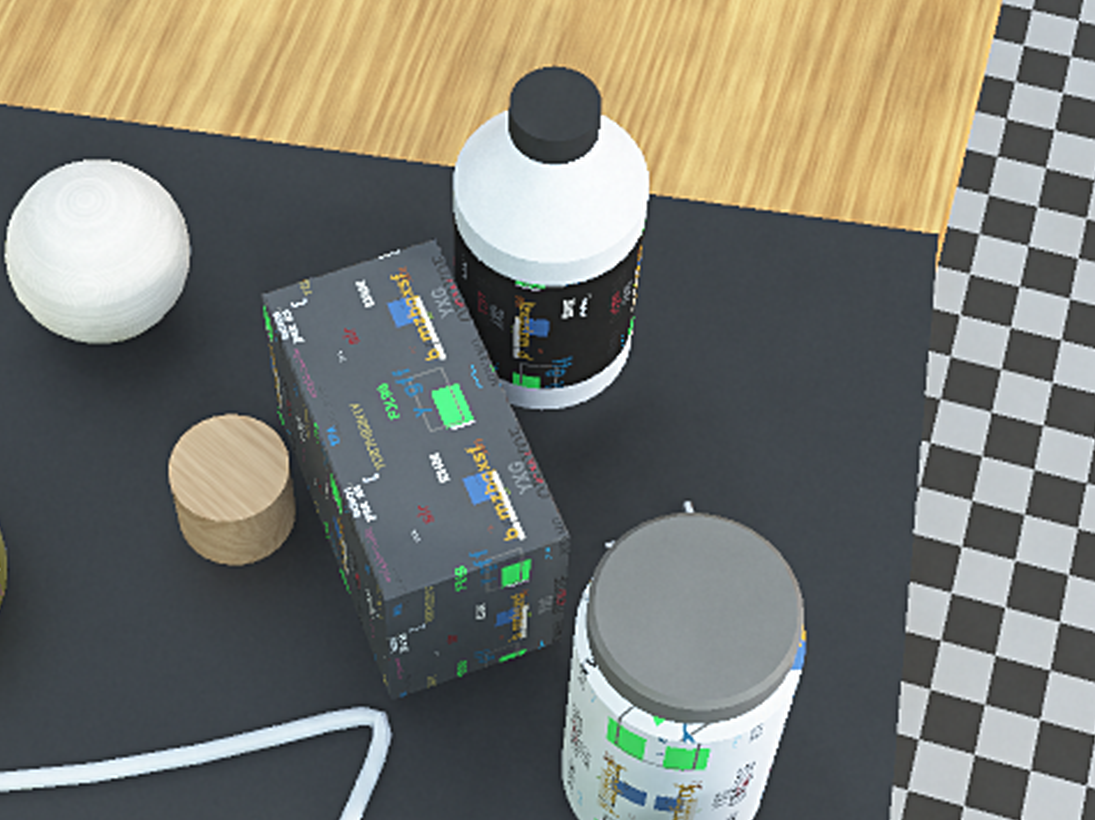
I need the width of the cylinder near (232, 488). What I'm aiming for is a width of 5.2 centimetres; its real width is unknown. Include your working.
Depth ≈ 80.7 cm
Endpoints: (174, 498), (289, 481)
Apparent span = √((289 − 174)² + (498 − 481)²) = 116 px
Focal length ≈ 2350 px
Real span = depth × apparent span ÷ focal length = 80.7 × 116 ÷ 2350 = 4.0 cm
